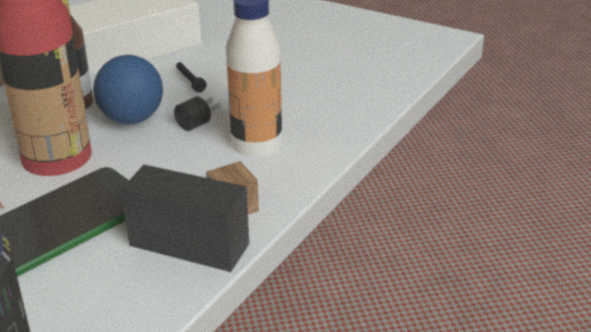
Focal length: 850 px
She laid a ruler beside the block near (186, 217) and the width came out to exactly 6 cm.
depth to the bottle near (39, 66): 65 cm
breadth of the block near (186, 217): 6 cm
